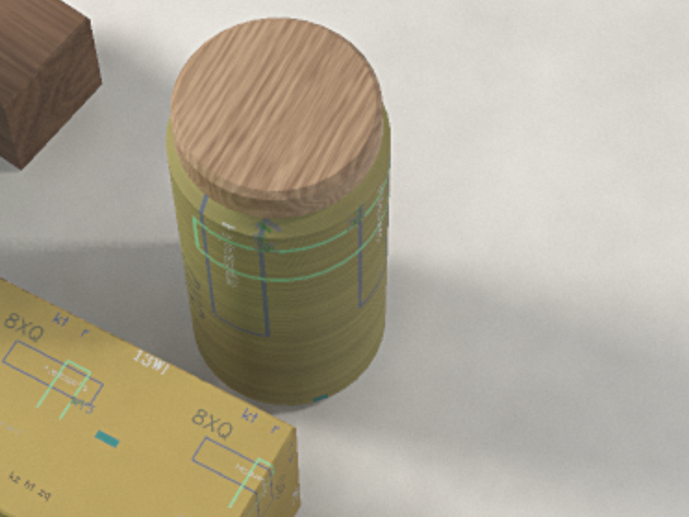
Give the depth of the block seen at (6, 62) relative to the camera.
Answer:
~759 millimeters
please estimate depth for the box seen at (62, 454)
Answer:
~666 millimeters
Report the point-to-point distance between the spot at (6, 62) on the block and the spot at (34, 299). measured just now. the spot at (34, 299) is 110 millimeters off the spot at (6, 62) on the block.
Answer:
110 millimeters
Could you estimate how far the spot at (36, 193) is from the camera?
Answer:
~797 millimeters
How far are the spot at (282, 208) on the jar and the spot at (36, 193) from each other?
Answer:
~192 millimeters
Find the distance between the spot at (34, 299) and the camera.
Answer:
~697 millimeters
